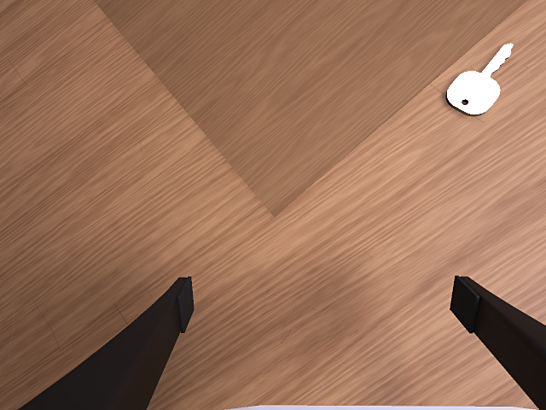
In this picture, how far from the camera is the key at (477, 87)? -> 20.4 cm
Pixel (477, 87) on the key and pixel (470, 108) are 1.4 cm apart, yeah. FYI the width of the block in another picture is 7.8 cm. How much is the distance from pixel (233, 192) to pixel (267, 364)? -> 10.8 cm
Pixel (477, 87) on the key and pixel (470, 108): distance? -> 1.4 cm
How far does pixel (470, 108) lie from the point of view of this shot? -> 20.4 cm
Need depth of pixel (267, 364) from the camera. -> 19.9 cm
